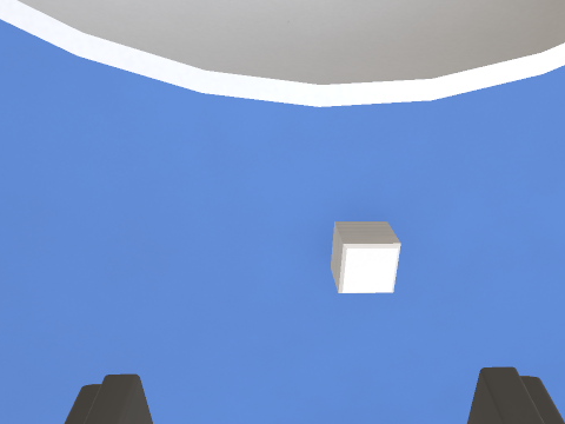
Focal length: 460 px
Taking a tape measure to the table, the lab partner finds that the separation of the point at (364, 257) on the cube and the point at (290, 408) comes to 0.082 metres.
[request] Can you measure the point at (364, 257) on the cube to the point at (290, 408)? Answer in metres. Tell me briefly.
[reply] The stated value is 0.082 metres.
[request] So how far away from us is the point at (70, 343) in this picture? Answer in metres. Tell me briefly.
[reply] Depth: 0.163 metres.
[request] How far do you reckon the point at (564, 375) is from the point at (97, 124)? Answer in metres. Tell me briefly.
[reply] It comes to 0.198 metres.
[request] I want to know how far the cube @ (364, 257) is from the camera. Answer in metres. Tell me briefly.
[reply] The camera is 0.136 metres from the cube @ (364, 257).
